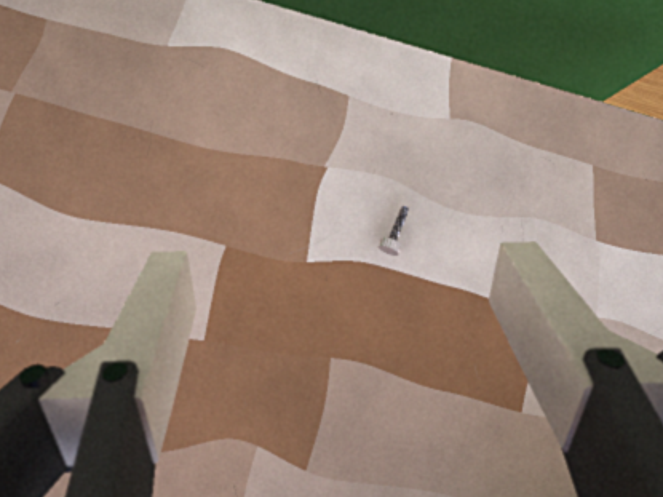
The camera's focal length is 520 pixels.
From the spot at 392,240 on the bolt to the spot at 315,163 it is 4.9 centimetres.
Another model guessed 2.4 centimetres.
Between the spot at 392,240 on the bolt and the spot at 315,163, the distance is 4.9 centimetres.
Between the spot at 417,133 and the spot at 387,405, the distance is 12.5 centimetres.
